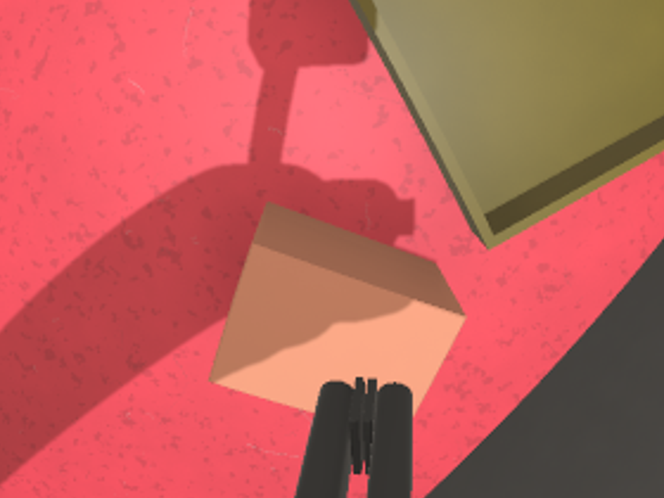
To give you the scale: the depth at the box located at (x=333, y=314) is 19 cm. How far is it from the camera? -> 19 cm.
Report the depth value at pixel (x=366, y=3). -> Around 18 cm.
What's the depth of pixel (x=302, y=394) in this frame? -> Around 20.2 cm.
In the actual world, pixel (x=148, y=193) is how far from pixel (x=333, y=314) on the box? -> Around 10.6 cm.
